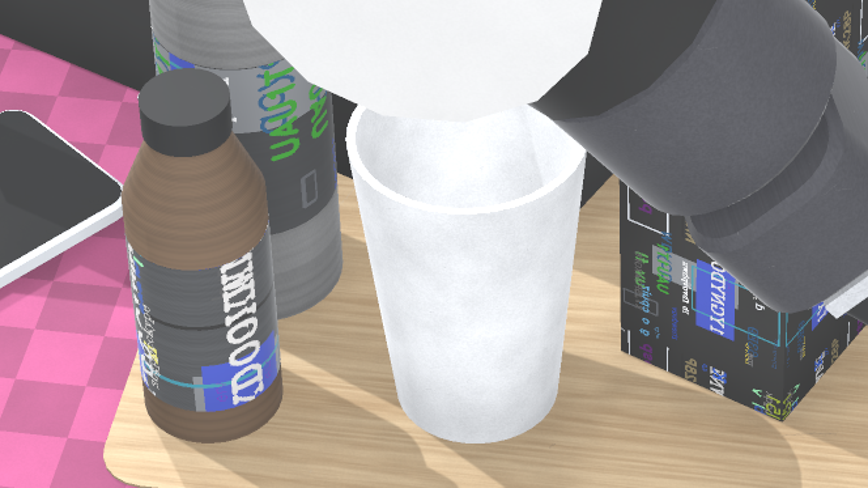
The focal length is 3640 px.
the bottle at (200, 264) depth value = 47 inches
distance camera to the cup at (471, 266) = 46.2 inches
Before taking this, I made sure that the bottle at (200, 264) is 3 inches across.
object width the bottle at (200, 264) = 3 inches
